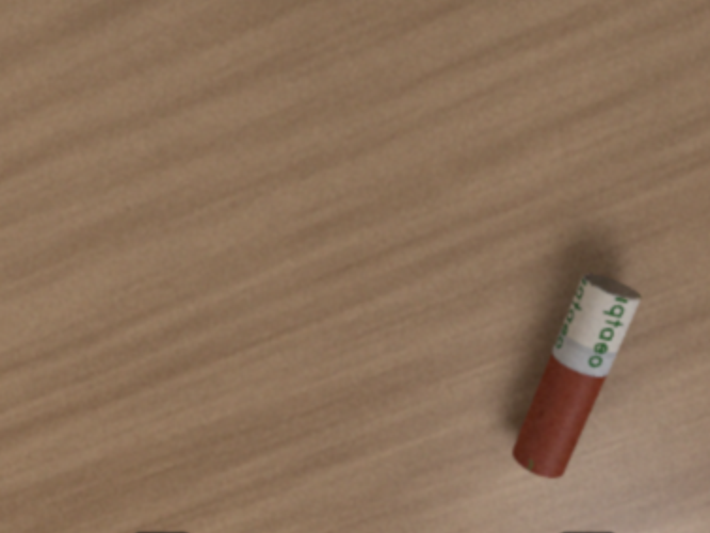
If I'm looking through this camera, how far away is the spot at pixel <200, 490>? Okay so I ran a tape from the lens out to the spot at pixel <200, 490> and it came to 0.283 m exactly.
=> 0.283 m
